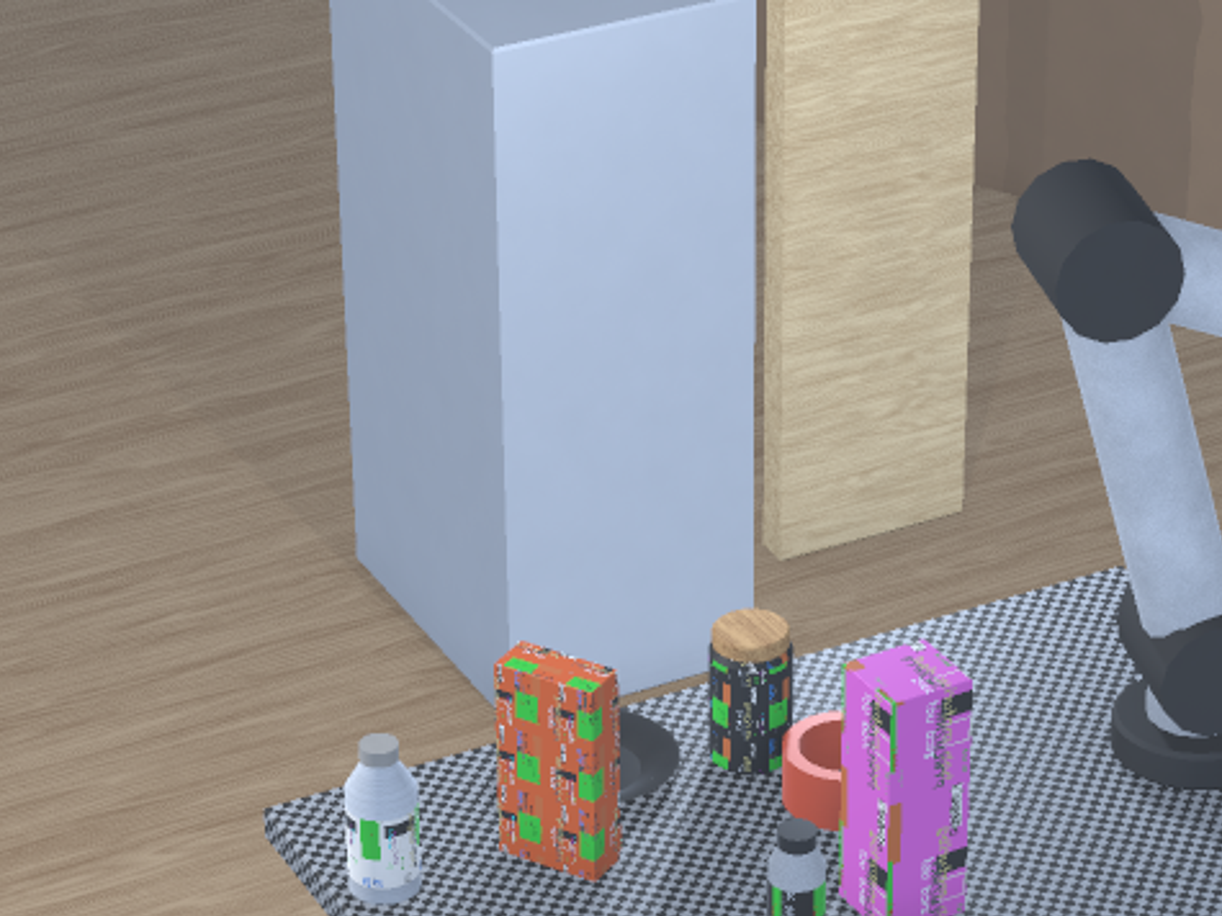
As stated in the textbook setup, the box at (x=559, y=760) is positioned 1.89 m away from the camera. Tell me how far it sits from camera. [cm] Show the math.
Depth ≈ 189.0 cm (from the question)
No estimate is needed, so the answer is 189.0 cm.
